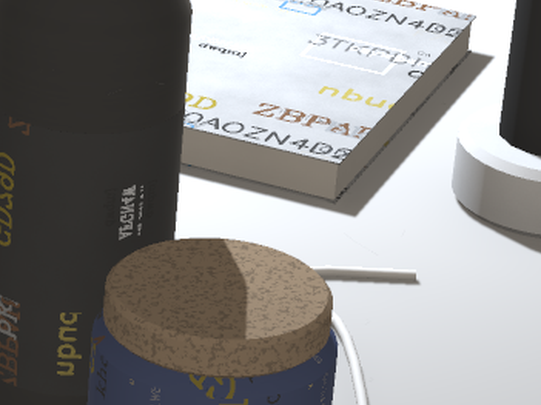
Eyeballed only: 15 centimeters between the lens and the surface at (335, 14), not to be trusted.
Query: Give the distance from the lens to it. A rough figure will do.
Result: 146 centimeters.
